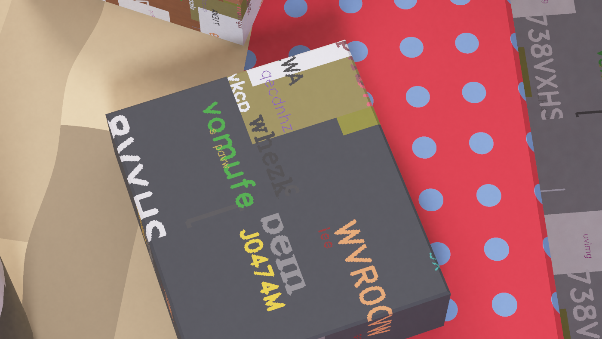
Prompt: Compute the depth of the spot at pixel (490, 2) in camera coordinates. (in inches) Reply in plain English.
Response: Measured from the camera, the spot at pixel (490, 2) is 20.1 in away.

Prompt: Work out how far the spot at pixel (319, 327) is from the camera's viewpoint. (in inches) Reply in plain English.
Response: Measured from the camera, the spot at pixel (319, 327) is 17.2 in away.

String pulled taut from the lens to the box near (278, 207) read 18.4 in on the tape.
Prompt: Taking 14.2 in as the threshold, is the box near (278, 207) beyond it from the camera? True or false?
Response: true

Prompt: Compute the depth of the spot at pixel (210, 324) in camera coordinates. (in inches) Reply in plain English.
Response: The depth at the spot at pixel (210, 324) is 17.8 in.

